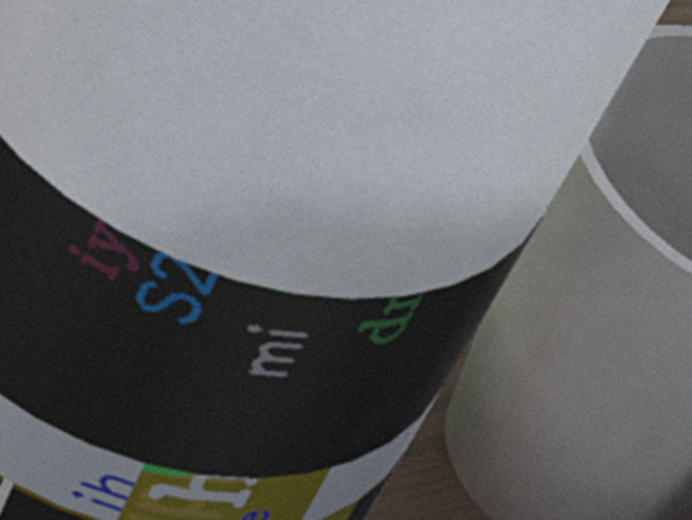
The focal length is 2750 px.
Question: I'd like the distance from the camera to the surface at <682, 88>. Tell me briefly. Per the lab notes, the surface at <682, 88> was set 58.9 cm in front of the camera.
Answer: I'll go with the given 58.9 cm.

